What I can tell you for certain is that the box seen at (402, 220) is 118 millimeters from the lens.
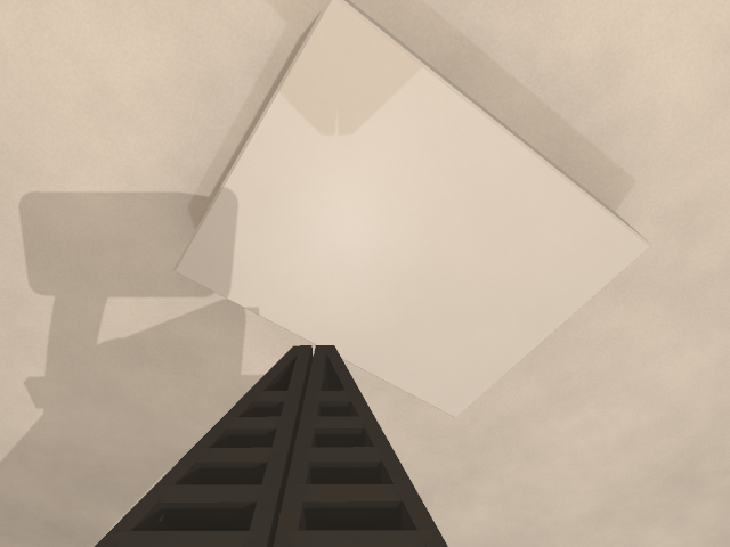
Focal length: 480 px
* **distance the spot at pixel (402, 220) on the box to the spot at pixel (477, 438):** 114 millimeters.
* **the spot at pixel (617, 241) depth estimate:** 121 millimeters.
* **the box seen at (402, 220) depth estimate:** 118 millimeters.
